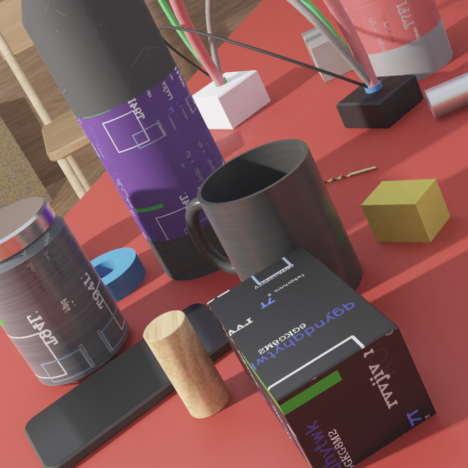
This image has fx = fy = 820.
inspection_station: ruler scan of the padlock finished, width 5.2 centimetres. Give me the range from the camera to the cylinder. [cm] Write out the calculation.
Real size ≈ 2.7 cm
Edge pixels: (167, 376), (207, 352)
Size in the image = √((207 − 167)² + (376 − 352)²) = 47 px
Depth = focal length × real size ÷ size in the image = 820 × 2.7 ÷ 47 = 47.1 cm
